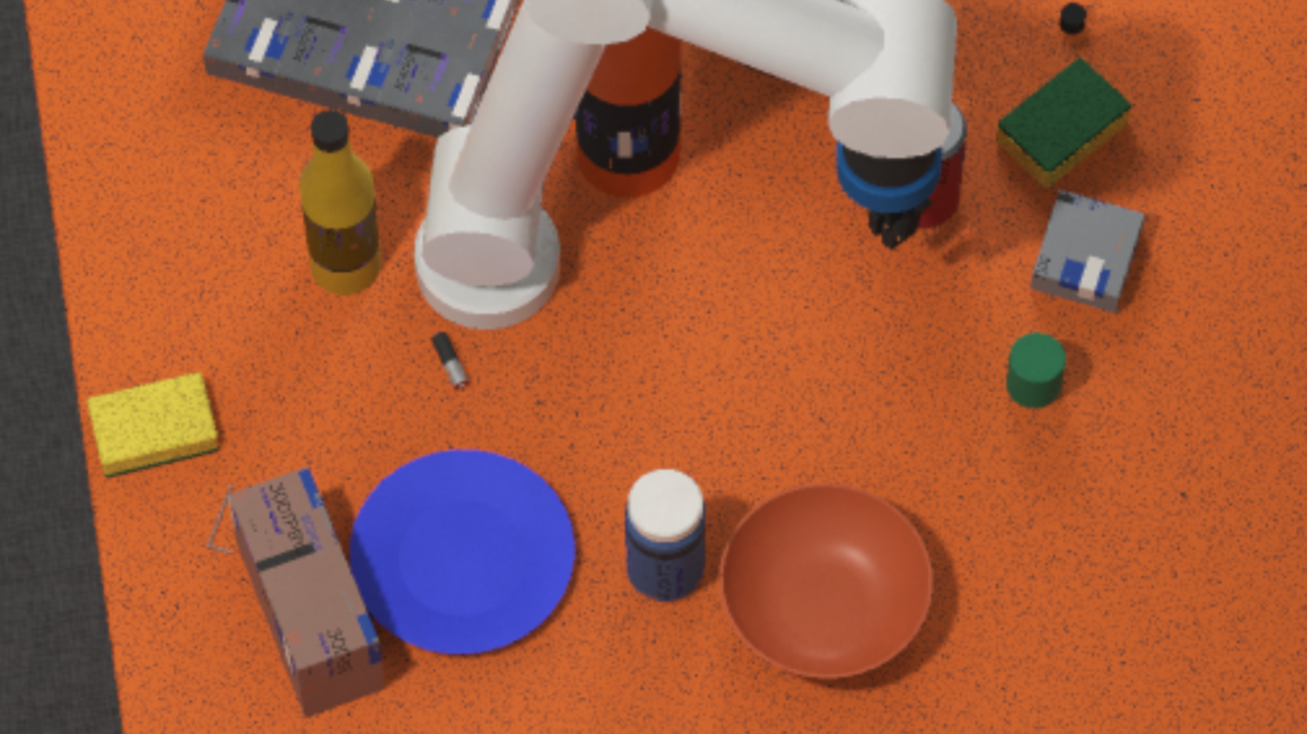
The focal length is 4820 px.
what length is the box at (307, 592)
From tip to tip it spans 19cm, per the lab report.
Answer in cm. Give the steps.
Real size ≈ 19.0 cm (as stated)
No estimate is needed, so the answer is 19.0 cm.
